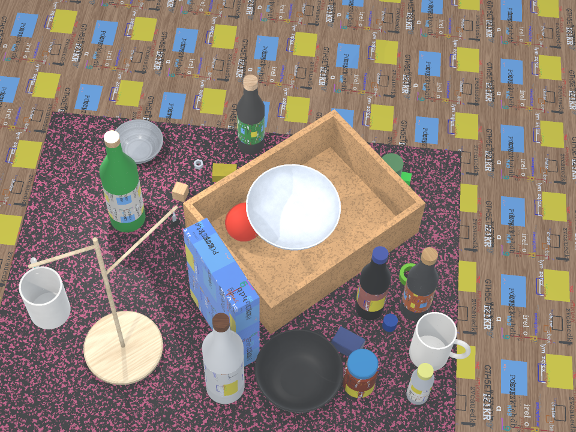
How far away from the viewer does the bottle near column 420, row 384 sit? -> 2.03m.
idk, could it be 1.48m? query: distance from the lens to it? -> 2.03m.
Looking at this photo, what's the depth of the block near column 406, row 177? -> 2.35m.
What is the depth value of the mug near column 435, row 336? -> 2.18m.
